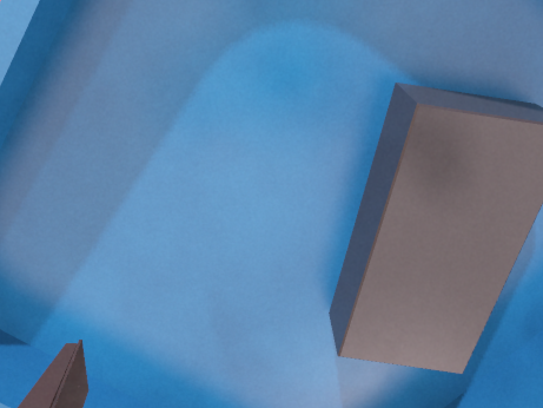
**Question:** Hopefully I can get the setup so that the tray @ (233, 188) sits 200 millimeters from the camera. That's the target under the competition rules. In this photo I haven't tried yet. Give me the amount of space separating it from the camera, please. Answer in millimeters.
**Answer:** Its depth is about 177 millimeters.

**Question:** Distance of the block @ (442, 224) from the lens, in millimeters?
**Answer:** Somewhere near 157 millimeters.

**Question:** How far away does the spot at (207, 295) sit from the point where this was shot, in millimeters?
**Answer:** 195 millimeters or so.

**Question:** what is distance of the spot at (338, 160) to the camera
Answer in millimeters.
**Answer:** 174 millimeters, roughly.

